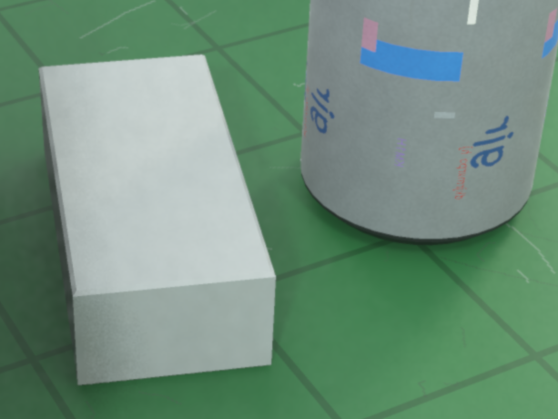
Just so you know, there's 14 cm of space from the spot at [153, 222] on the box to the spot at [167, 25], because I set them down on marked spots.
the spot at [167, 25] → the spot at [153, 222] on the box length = 14 cm.
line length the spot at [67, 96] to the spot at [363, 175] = 7.8 cm.
